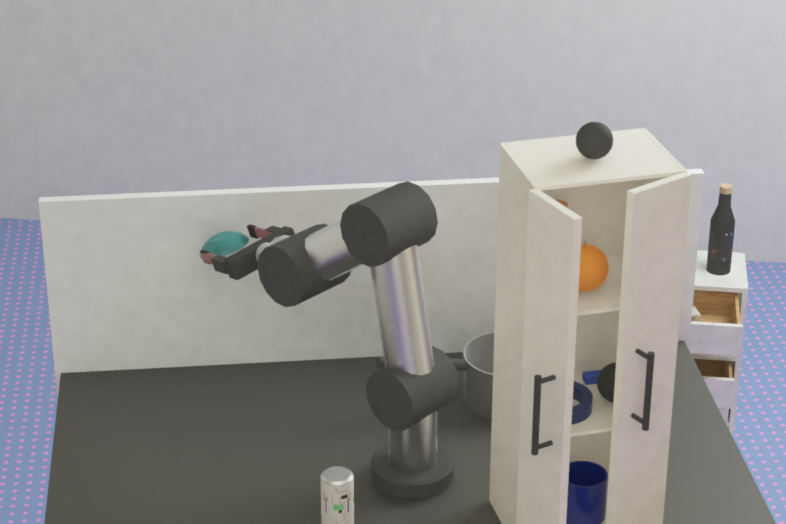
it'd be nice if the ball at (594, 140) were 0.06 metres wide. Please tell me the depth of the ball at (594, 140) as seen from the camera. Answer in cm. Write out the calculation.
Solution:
Actual size ≈ 5.6 cm
Edge pixels: (581, 153), (607, 127)
Size in pixels = sqrt((607 - 581)^2 + (153 - 127)^2) = 37 px
Focal length ≈ 1840 px
Distance = focal length * actual size / size in pixels = 1840 * 5.6 / 37 = 278.5 cm
